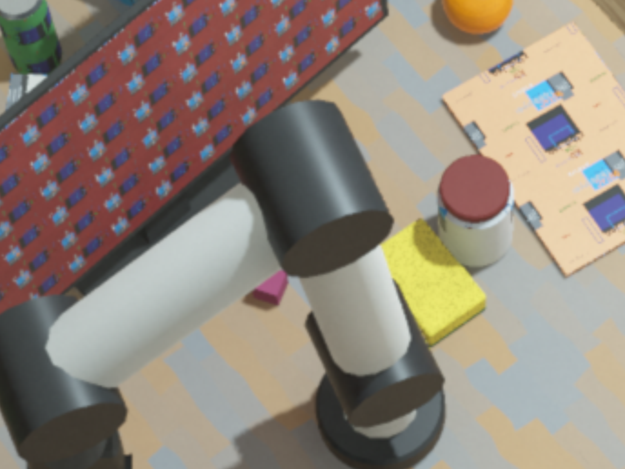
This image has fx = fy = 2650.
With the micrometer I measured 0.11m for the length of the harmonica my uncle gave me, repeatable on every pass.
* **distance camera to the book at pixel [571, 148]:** 2.66m
